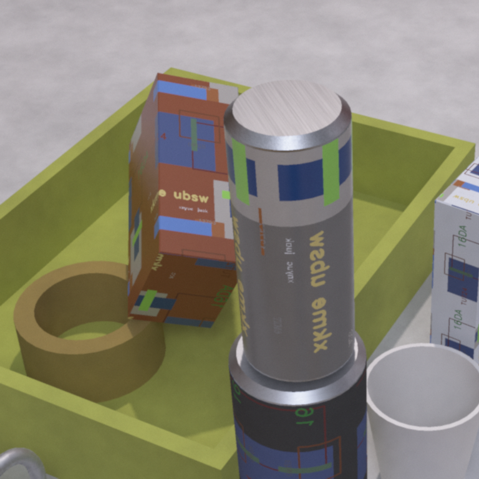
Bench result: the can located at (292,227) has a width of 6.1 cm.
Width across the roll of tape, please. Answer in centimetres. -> 10.5 cm
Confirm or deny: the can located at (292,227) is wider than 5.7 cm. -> yes
